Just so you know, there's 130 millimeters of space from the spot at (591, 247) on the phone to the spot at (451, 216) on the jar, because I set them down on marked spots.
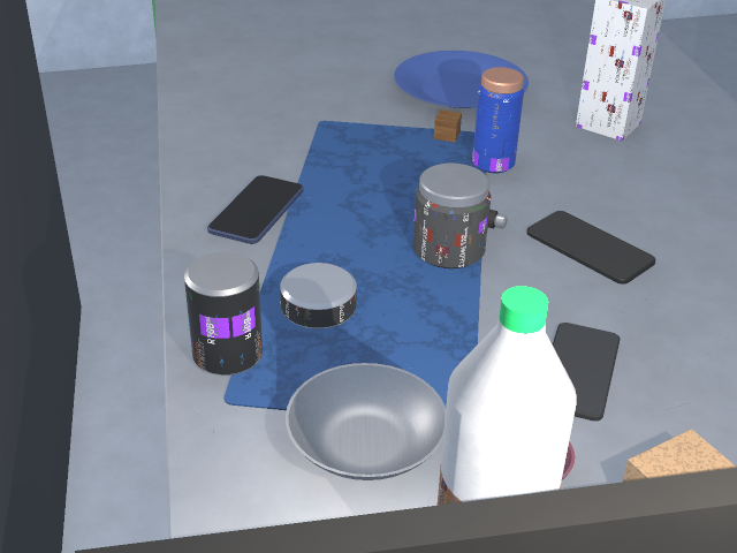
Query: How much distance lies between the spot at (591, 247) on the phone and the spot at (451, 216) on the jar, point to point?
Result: 130 millimeters.
